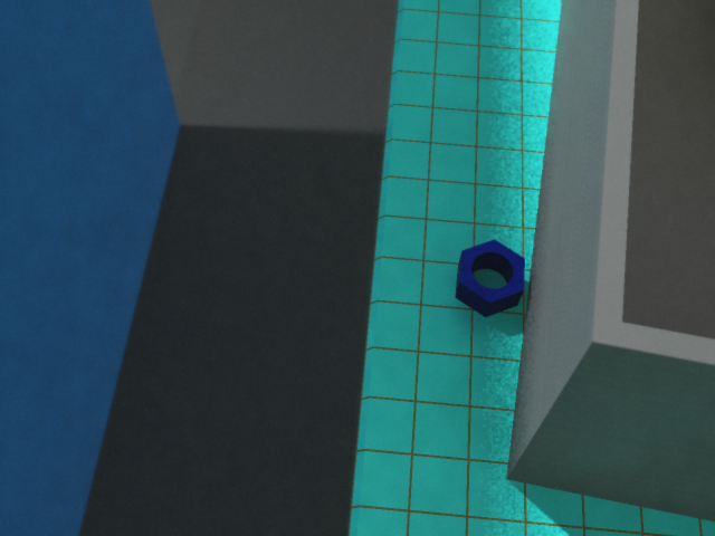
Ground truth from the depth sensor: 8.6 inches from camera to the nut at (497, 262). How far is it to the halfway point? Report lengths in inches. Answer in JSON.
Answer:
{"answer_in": 4.3}
